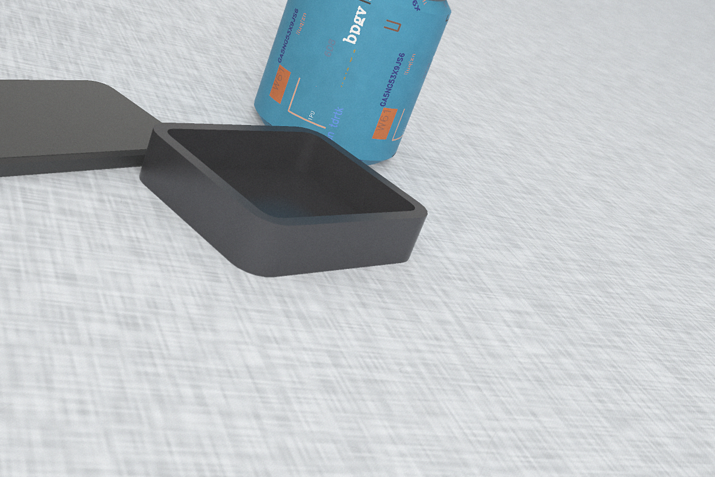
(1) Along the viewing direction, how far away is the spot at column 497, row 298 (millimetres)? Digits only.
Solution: 459
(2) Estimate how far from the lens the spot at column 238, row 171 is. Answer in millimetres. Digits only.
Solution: 477
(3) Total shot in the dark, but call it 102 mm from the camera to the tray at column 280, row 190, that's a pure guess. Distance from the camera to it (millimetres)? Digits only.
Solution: 474
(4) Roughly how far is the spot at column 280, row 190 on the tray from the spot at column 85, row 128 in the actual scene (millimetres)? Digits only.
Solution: 90
